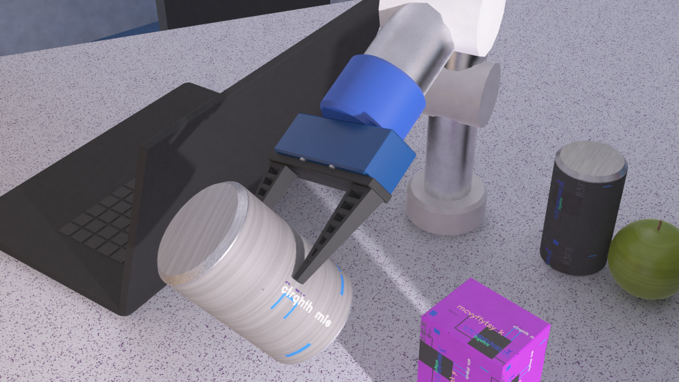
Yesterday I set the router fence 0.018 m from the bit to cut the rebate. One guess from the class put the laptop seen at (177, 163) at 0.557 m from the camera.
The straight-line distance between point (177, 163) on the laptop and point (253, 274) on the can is 0.233 m.
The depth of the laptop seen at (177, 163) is 0.72 m.
